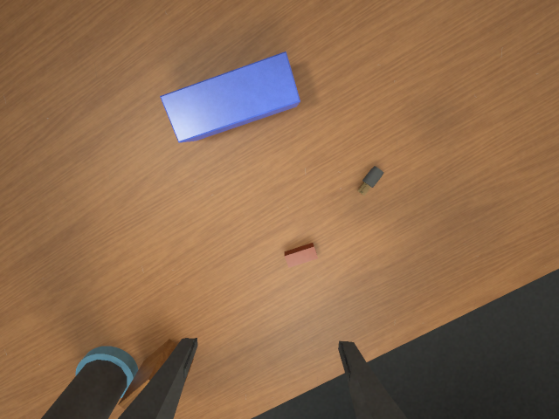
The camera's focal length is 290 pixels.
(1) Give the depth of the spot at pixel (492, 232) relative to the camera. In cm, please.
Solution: 41.5
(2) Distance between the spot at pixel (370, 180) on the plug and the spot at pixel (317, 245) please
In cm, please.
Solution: 11.8
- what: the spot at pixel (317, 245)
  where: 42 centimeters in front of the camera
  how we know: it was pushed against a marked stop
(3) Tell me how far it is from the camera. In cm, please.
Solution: 42
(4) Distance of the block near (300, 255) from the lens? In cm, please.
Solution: 40.7
